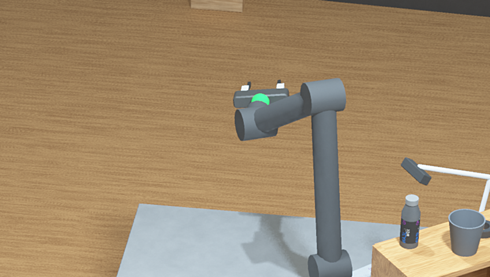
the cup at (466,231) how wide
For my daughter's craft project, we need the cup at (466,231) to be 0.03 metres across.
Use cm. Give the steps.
Depth: about 476.7 cm
Endpoints: (449, 232), (482, 232)
Span in the image = 482 - 449 = 33 px
Focal length: about 2080 px
Physical span = depth * span in the image / focal length = 476.7 * 33 / 2080 = 7.6 cm
